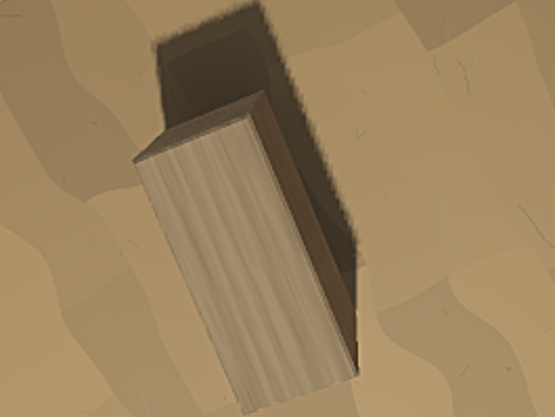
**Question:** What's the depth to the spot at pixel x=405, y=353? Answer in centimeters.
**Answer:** 35.3 cm.

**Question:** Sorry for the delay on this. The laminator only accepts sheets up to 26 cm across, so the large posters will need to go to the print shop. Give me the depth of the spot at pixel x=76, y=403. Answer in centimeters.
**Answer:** 36.6 cm.

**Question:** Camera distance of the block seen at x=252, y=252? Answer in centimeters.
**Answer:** 28.9 cm.

